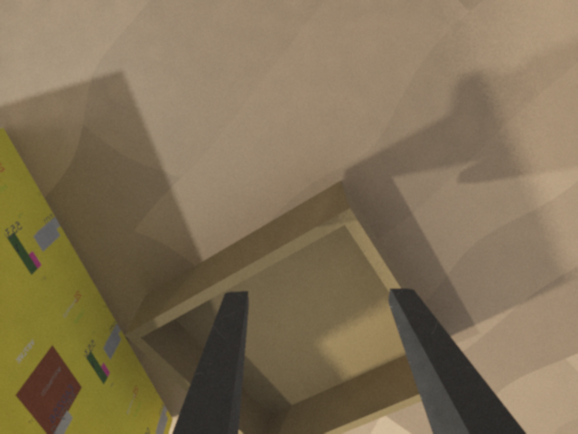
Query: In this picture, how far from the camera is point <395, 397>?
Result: 16.8 centimetres.
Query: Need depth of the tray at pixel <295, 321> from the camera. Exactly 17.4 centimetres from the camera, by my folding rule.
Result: 17.4 centimetres.
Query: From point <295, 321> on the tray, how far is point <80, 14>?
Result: 13.9 centimetres.
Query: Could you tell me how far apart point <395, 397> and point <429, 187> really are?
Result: 9.1 centimetres.
